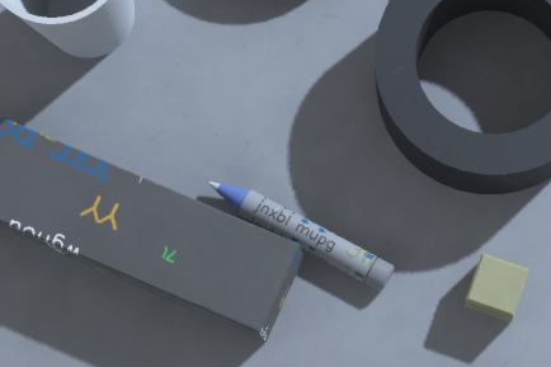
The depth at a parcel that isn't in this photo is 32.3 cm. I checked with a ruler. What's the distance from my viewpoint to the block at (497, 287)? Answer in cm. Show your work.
True size: about 2.5 cm
Edges: (472, 279), (520, 296)
Size in the image = sqrt((520 - 472)^2 + (296 - 279)^2) = 51 px
Focal length: about 1840 px
Depth = focal length * true size / size in the image = 1840 * 2.5 / 51 = 90.2 cm
